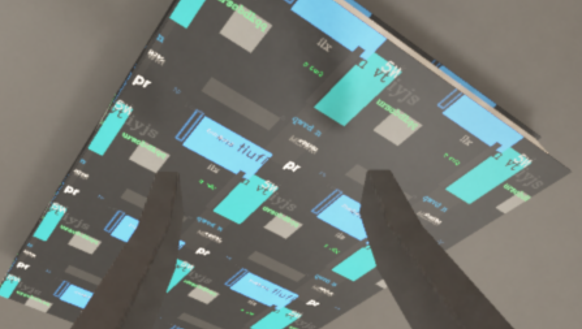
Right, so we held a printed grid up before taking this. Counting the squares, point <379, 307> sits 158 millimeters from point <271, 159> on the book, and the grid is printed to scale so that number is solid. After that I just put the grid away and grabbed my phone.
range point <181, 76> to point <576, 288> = 258 millimeters
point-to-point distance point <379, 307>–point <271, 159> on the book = 158 millimeters
